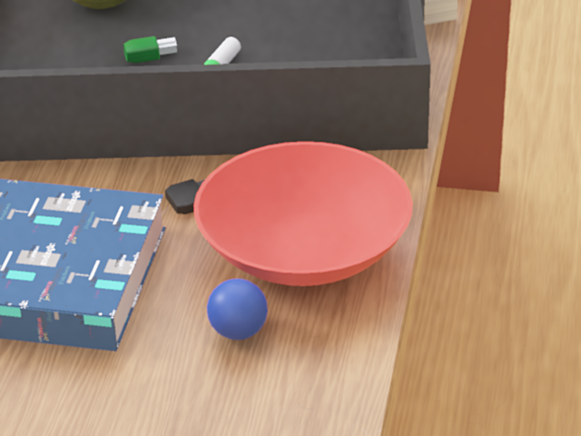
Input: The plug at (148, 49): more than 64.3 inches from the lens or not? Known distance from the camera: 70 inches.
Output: Yes.
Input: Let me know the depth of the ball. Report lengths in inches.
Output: 55.8
